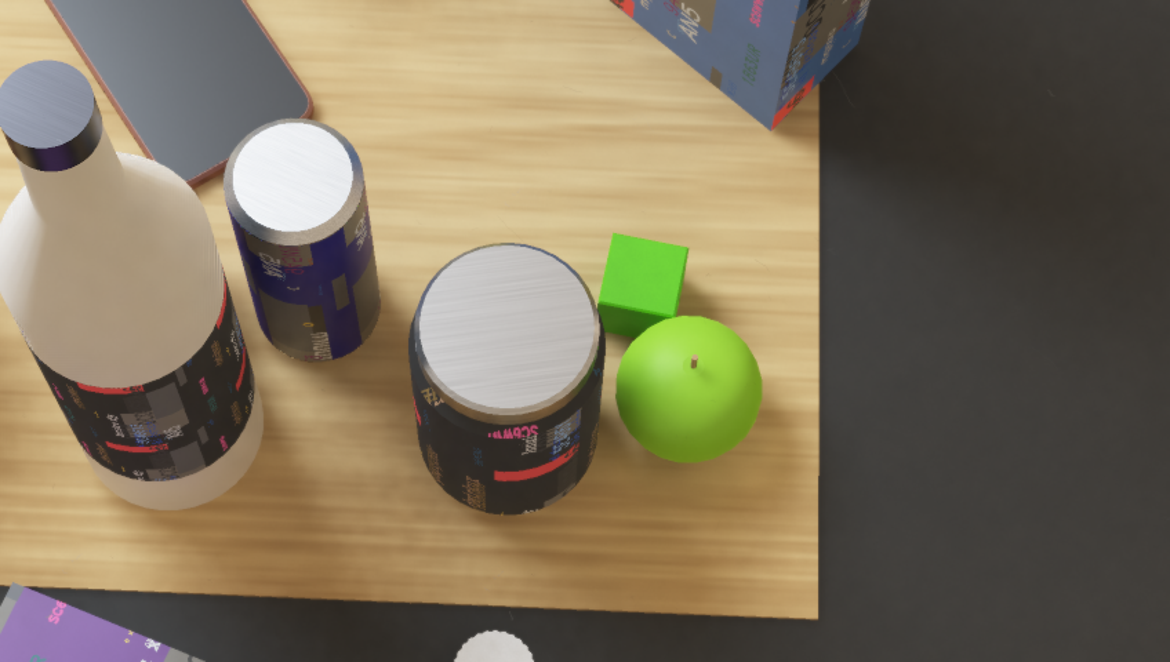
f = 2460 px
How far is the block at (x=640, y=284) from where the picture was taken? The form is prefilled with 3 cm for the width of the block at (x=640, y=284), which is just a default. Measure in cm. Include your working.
Real size ≈ 3.2 cm
Edge pixels: (603, 281), (679, 296)
Size in the image = √((679 − 603)² + (296 − 281)²) = 77 px
Distance = focal length × real size ÷ size in the image = 2460 × 3.2 ÷ 77 = 102.2 cm
